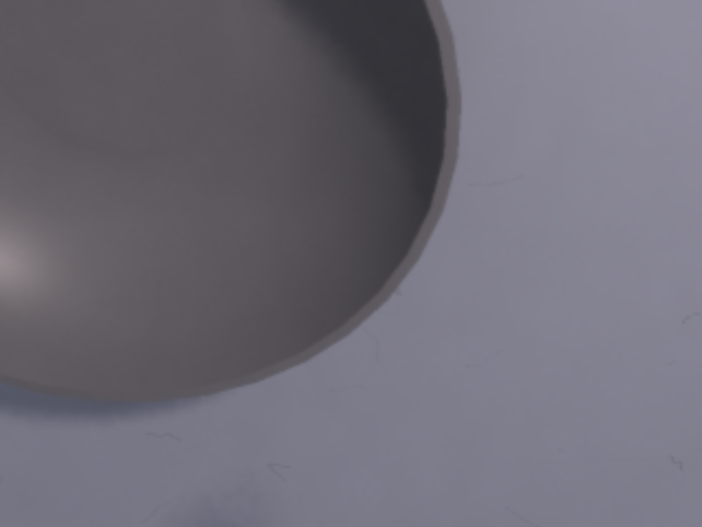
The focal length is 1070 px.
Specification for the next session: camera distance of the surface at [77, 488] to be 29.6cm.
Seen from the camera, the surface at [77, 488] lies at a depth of 35.5cm.
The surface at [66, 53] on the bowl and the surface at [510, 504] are 20.2cm apart.
